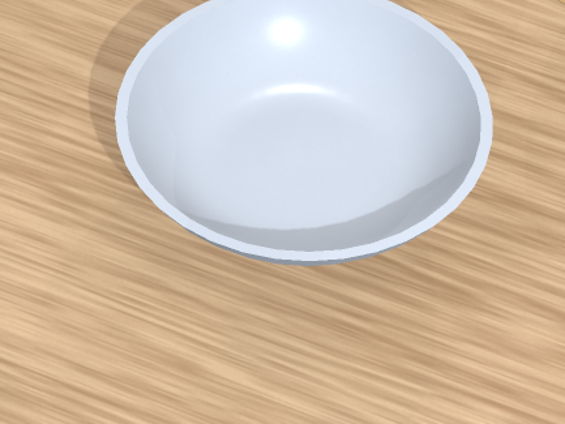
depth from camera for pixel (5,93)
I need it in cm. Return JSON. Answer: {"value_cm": 89.4}
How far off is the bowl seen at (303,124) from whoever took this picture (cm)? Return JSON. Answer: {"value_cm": 88.4}
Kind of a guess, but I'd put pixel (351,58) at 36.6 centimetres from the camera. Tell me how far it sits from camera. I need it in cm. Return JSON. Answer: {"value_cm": 89.2}
